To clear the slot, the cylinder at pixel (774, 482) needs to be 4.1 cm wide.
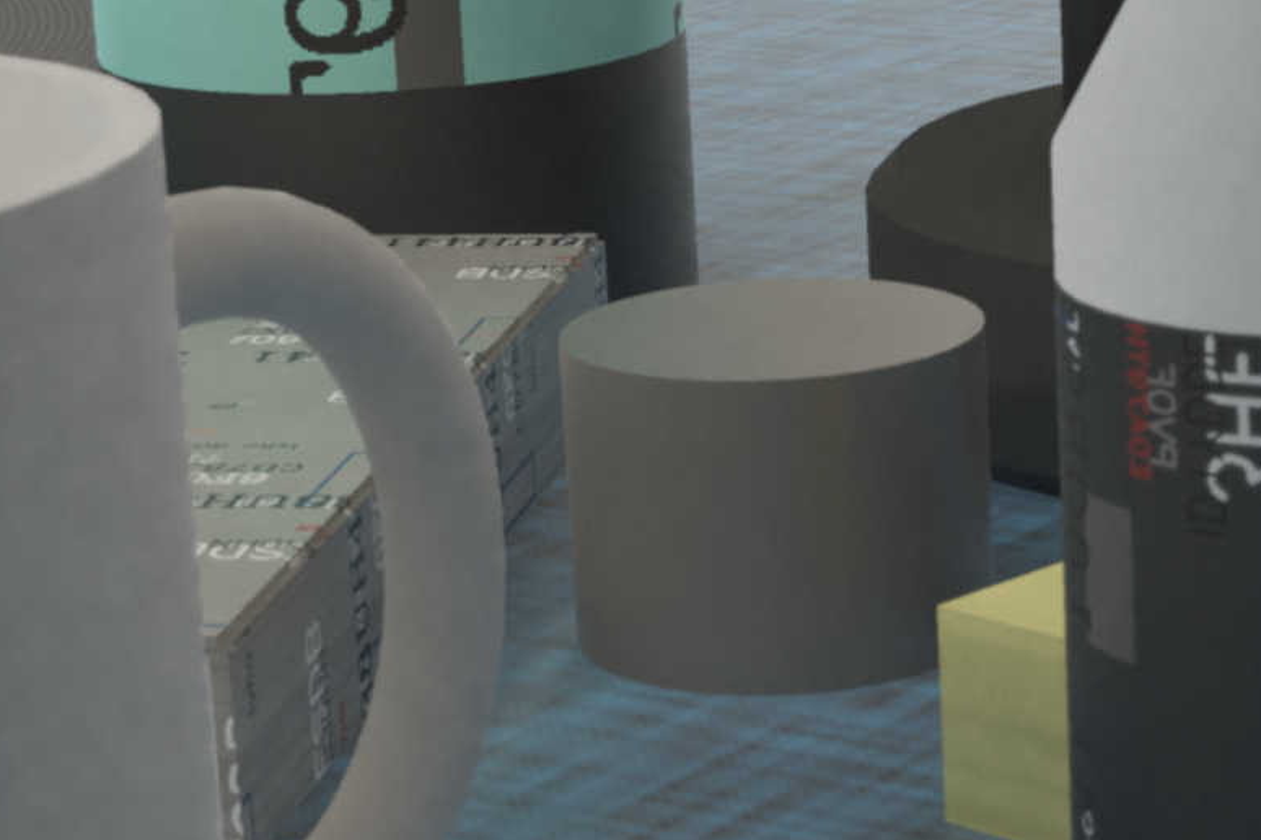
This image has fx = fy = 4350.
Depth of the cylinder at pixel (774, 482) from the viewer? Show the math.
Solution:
Physical size ≈ 4.6 cm
Opposite edges: (569, 494), (989, 479)
Size in the image = sqrt((989 - 569)^2 + (494 - 479)^2) = 420 px
Depth = focal length * physical size / size in the image = 4350 * 4.6 / 420 = 47.6 cm
